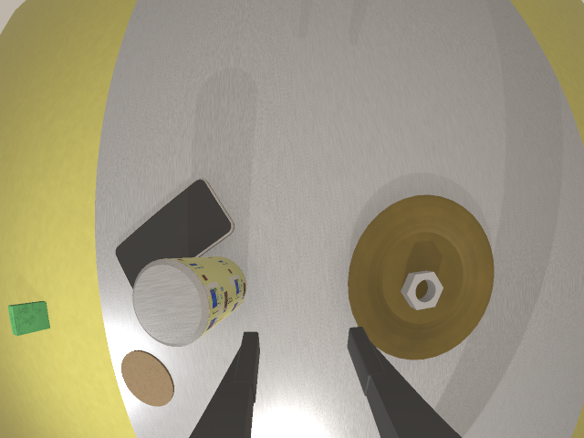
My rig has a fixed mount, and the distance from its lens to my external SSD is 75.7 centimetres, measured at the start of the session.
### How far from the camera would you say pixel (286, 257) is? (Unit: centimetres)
Around 28.8 cm.

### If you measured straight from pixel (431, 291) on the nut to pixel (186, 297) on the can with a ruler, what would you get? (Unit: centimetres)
About 24.5 cm.

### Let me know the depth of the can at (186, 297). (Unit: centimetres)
That's 16.7 cm.

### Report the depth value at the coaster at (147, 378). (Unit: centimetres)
Somewhere near 27.5 cm.

